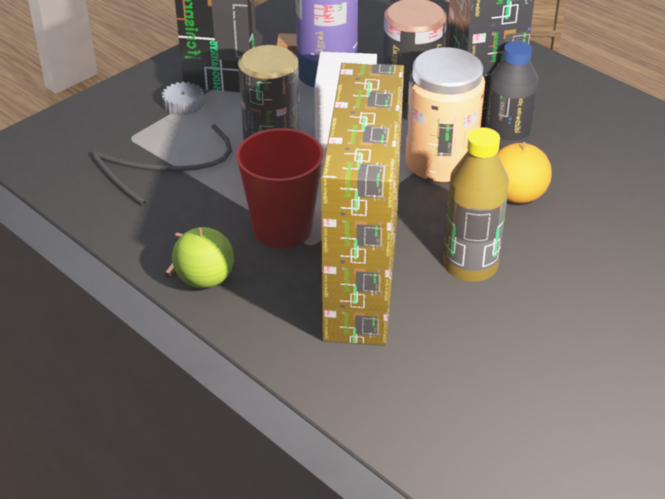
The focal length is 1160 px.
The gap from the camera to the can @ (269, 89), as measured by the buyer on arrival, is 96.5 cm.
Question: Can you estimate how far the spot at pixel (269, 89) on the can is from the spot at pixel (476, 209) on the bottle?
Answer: 21.8 cm

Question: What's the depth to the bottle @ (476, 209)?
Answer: 85.7 cm

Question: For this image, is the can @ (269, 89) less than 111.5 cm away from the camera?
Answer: yes

